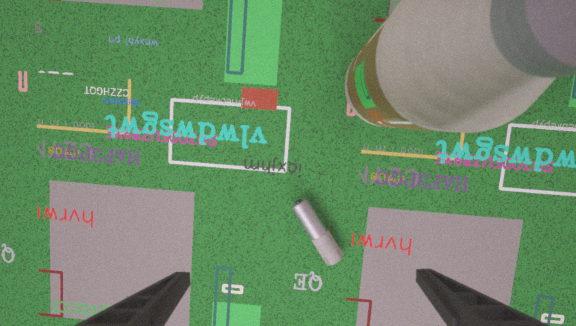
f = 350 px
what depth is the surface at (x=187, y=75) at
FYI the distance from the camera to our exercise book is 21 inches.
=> 10 inches
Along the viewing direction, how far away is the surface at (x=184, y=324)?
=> 11 inches
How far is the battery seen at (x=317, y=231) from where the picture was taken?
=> 10 inches
